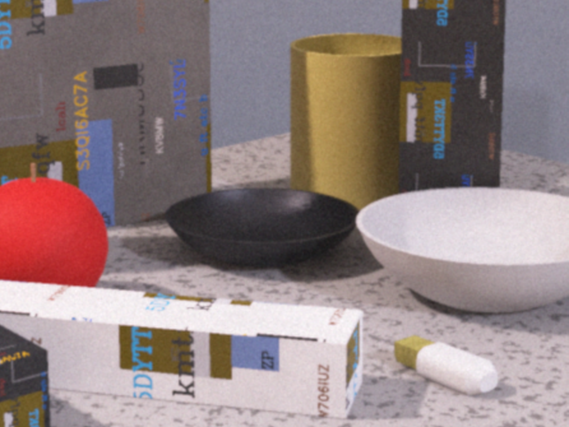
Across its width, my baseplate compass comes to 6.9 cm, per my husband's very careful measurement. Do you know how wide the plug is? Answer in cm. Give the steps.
Depth ≈ 74.9 cm
Edge pixels: (438, 381), (451, 347)
Size in the image = √((451 - 438)² + (381 - 347)²) = 36 px
Focal length ≈ 1550 px
Actual size = depth · size in the image / focal length = 74.9 · 36 / 1550 = 1.7 cm
